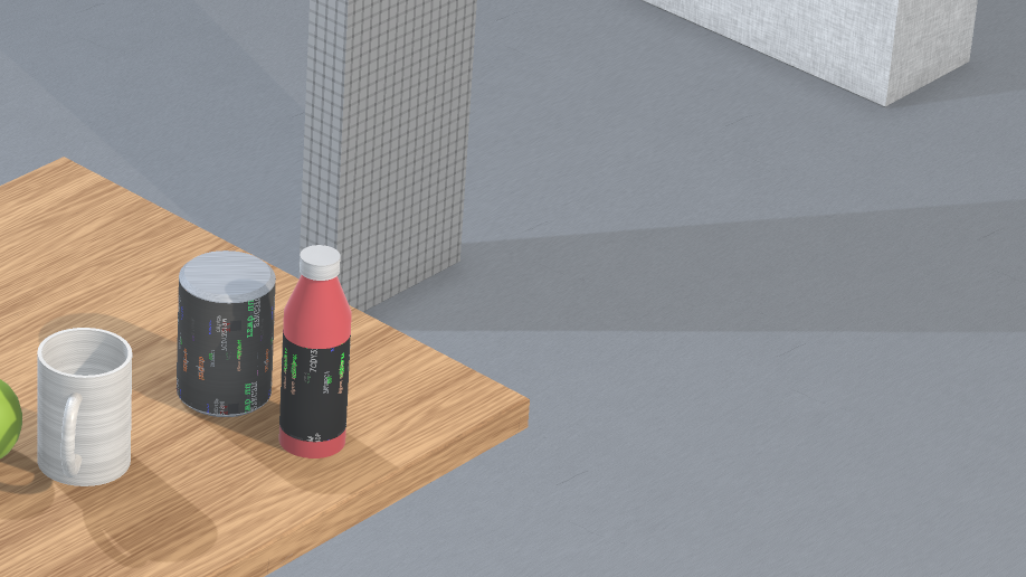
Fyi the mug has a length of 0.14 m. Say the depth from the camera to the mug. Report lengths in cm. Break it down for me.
Physical size ~ 14.0 cm (from the question)
Edge pixels: (84, 328), (84, 485)
Apparent size = 485 - 328 = 157 px
Focal length ~ 4200 px
Depth = focal length * physical size / apparent size = 4200 * 14.0 / 157 = 374.5 cm
